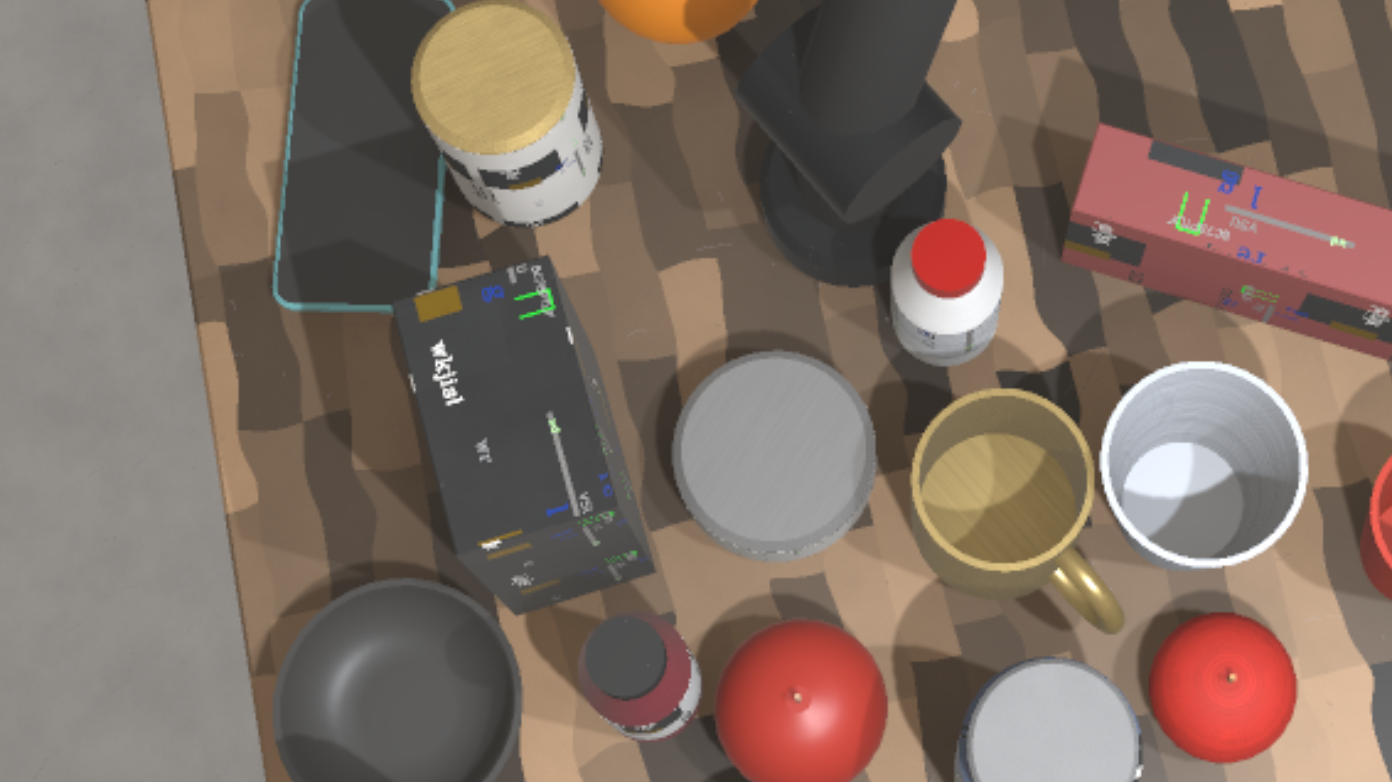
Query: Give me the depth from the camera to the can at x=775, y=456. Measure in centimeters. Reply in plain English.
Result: Close to 117.5 centimeters.
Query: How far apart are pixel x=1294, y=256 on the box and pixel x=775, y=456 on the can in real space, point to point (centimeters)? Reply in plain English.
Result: Looks like 23.1 centimeters.
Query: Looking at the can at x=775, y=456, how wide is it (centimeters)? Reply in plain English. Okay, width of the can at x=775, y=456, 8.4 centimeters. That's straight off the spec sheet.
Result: 8.4 centimeters wide.
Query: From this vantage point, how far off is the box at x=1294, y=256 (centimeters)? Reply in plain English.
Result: The depth is 115.3 centimeters.
